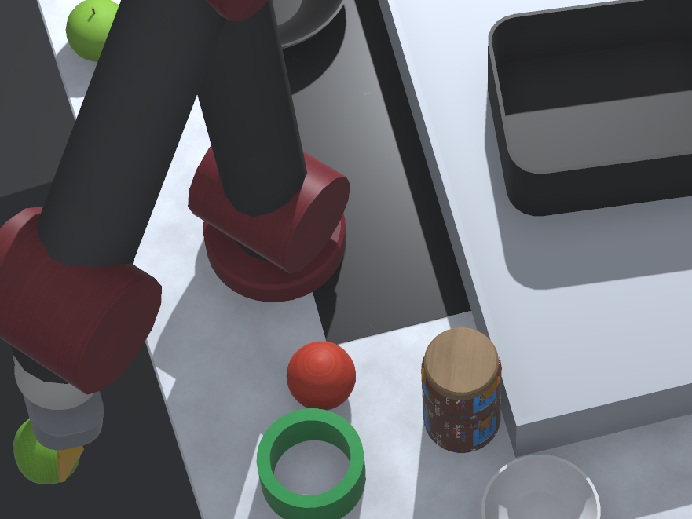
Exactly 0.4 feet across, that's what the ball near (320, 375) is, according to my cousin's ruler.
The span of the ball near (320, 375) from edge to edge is 0.4 feet.
